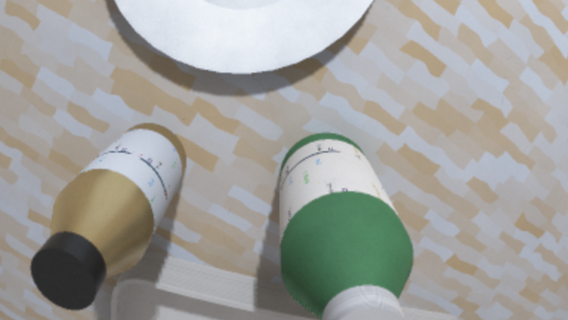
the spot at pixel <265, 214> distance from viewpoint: 29 cm
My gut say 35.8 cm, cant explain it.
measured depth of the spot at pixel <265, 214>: 29 cm
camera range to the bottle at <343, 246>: 15.9 cm
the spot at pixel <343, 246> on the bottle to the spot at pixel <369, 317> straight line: 3.3 cm
